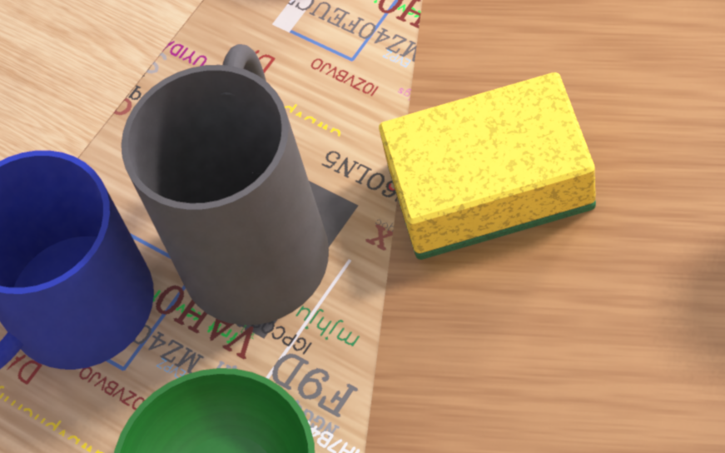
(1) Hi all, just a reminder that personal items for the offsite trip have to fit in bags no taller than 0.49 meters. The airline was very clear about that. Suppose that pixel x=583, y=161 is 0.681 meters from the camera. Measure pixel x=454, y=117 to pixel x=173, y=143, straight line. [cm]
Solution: 11.6
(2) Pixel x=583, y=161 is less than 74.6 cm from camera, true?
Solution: yes
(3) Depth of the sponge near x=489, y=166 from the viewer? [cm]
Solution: 68.6
